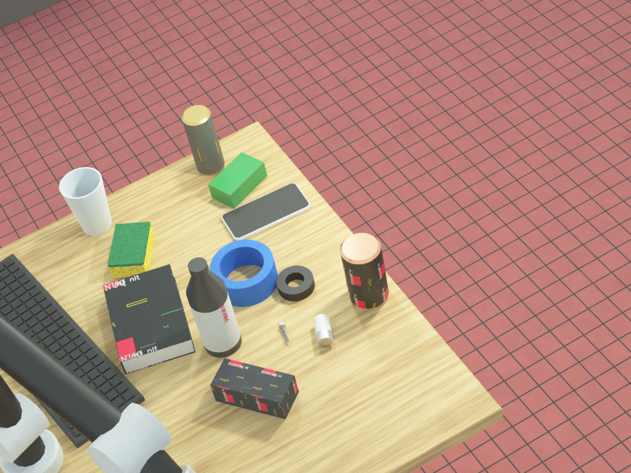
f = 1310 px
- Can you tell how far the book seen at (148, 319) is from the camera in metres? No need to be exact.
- roughly 2.2 meters
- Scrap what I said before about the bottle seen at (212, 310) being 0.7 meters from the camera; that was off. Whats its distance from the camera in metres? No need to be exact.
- roughly 2 meters
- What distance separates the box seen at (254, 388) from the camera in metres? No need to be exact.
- roughly 2 meters
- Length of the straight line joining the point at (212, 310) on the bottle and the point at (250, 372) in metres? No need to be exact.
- roughly 0.1 meters
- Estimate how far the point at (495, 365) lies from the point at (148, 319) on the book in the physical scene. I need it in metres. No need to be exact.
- roughly 1 meter
